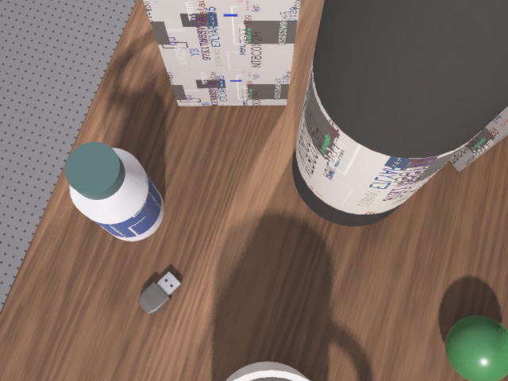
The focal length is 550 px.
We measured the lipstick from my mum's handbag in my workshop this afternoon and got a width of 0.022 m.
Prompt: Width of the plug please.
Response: Roughly 0.017 m

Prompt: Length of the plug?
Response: Roughly 0.03 m

